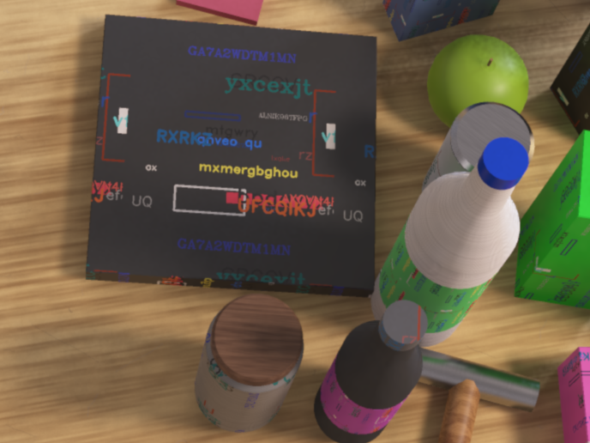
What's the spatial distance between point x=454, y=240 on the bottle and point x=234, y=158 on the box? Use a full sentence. The segment joining point x=454, y=240 on the bottle and point x=234, y=158 on the box has a length of 268 millimeters.
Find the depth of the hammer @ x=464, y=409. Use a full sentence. The distance from the camera to the hammer @ x=464, y=409 is 1287 millimeters.
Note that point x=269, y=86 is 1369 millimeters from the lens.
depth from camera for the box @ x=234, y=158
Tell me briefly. The box @ x=234, y=158 is at a depth of 1343 millimeters.
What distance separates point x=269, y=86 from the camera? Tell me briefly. Point x=269, y=86 has a depth from the camera of 1369 millimeters.
